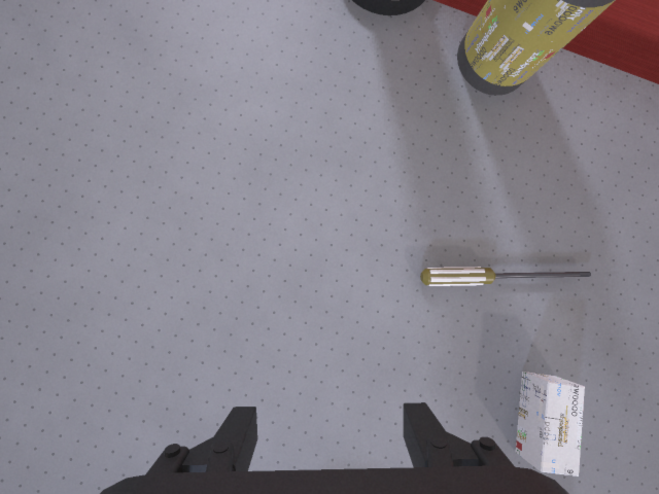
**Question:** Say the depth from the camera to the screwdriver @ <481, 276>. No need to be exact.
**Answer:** approx. 0.28 m

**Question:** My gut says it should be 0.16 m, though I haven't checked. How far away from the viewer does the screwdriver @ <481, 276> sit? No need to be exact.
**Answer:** approx. 0.28 m

